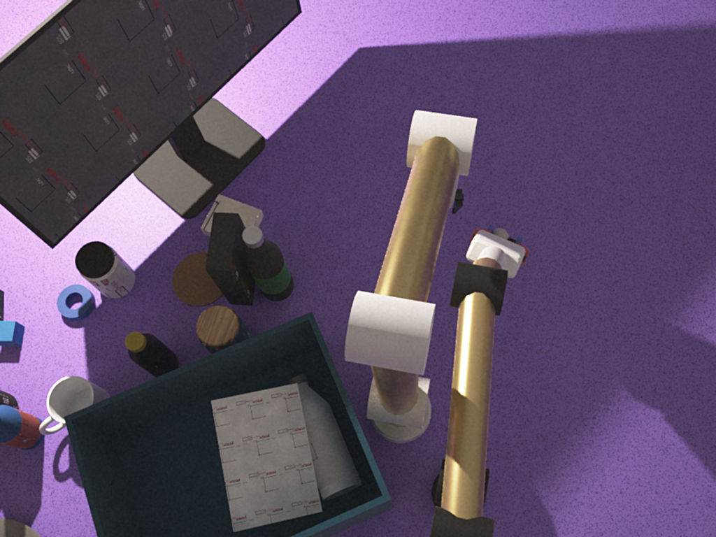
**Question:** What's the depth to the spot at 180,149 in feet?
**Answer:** ~4.8 ft

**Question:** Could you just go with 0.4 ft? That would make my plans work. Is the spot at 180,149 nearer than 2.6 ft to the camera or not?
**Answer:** no

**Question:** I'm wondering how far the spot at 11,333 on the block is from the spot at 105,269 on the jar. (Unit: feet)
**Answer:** ~0.7 ft

